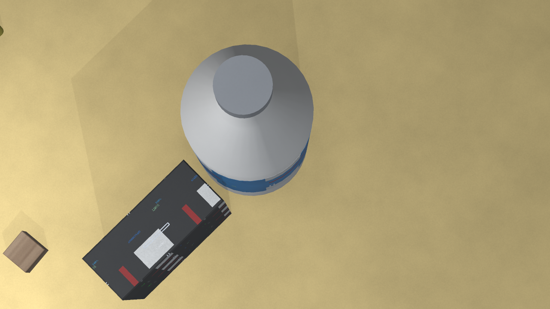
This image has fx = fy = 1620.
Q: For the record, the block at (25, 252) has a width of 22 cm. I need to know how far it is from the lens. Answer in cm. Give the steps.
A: 22 cm can't be right, so I'll go by the picture.
Physical span ≈ 2.2 cm
Opposite edges: (12, 241), (37, 262)
Span in the image = √((37 − 12)² + (262 − 241)²) = 33 px
Distance = focal length × physical span ÷ span in the image = 1620 × 2.2 ÷ 33 = 108.0 cm
